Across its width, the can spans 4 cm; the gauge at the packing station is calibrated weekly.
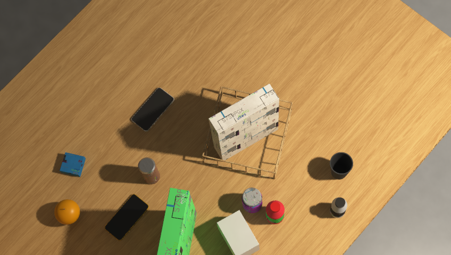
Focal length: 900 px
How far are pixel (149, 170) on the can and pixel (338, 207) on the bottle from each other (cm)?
The straight-line distance between pixel (149, 170) on the can and pixel (338, 207) on the bottle is 45 cm.

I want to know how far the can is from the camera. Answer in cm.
Seen from the camera, the can lies at a depth of 212 cm.

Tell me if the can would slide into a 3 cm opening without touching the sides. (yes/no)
No

